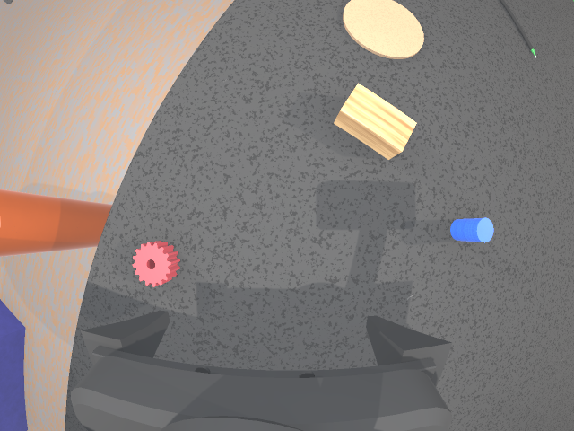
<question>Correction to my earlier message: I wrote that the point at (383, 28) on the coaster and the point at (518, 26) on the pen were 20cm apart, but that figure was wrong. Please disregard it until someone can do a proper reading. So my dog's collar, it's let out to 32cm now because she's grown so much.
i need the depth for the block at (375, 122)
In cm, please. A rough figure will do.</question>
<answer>20cm.</answer>
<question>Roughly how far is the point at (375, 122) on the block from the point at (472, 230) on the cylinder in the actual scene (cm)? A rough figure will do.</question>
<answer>12cm.</answer>
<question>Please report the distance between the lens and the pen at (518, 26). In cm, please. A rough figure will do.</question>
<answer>23cm.</answer>
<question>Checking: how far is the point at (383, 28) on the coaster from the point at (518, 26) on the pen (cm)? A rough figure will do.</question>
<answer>26cm.</answer>
